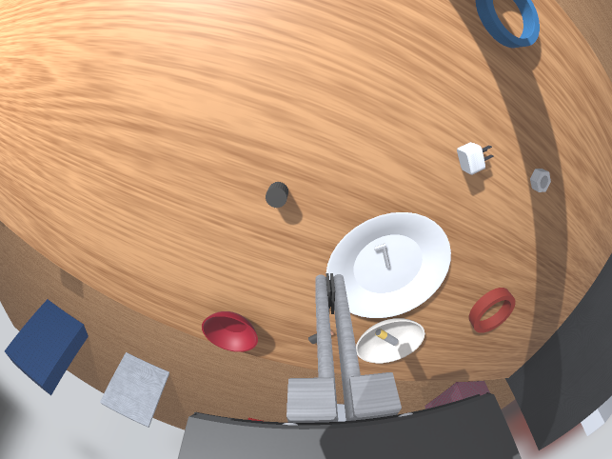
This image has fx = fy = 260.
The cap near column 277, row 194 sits 27.8 centimeters from the camera.
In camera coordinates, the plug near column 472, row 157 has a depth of 24.3 centimeters.
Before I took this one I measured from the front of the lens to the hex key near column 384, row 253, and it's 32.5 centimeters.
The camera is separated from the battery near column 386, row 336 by 39.5 centimeters.
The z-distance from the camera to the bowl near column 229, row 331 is 41.3 centimeters.
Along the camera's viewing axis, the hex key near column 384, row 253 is 32.5 centimeters out.
